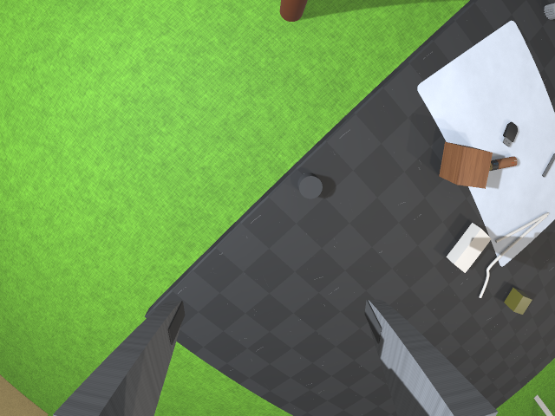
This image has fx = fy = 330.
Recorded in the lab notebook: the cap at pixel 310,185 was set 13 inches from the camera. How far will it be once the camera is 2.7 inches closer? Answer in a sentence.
That would be 10.3 inches.
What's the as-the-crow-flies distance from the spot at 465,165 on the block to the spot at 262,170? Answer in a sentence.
The direct distance between the spot at 465,165 on the block and the spot at 262,170 works out to 34.1 inches.
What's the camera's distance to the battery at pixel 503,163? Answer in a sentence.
The distance from the camera to the battery at pixel 503,163 is 13 inches.
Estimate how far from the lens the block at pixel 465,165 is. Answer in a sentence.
The distance between the lens and the block at pixel 465,165 is 11.9 inches.
